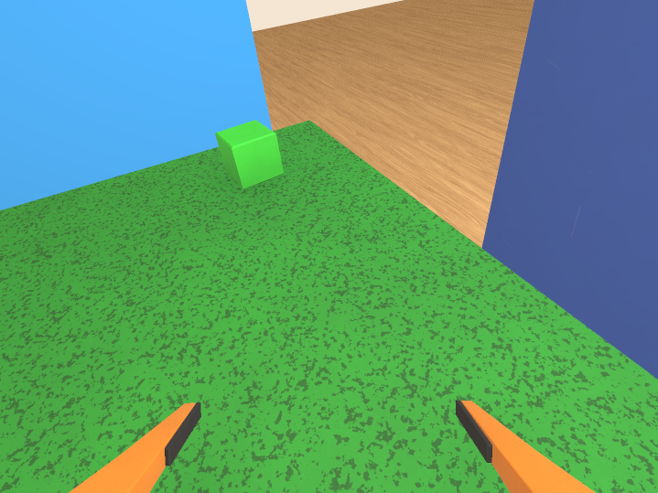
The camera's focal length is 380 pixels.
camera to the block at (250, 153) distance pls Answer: Approx. 29.3 centimeters.
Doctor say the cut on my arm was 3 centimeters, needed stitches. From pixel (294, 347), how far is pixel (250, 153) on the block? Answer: Approx. 16.7 centimeters.
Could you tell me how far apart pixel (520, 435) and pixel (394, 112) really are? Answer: Approx. 207 centimeters.
